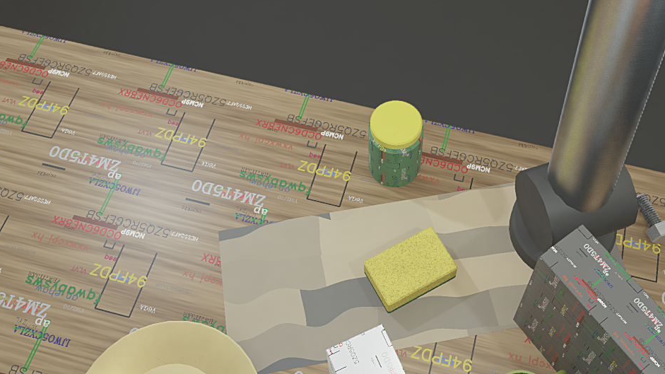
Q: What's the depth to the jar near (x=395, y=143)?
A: The jar near (x=395, y=143) sits about 109 cm away.
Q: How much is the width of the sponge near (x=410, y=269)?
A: Probably around 7.4 cm.
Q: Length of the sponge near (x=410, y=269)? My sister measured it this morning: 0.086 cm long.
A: 0.086 cm can't be right. It looks like about 10.8 cm.
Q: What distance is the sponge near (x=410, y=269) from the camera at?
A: I'd estimate 108.7 cm.
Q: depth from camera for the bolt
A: 114 cm or so.
